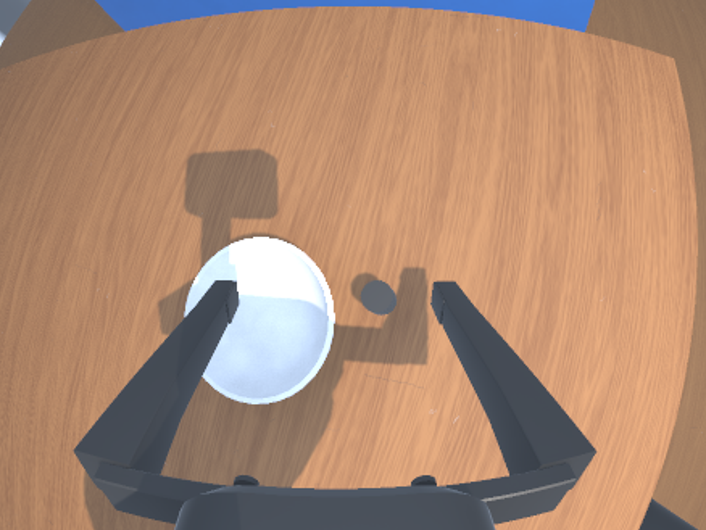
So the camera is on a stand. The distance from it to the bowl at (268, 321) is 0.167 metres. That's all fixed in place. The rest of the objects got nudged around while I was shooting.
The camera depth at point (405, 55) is 0.184 metres.
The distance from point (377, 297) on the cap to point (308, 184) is 0.068 metres.
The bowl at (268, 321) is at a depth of 0.167 metres.
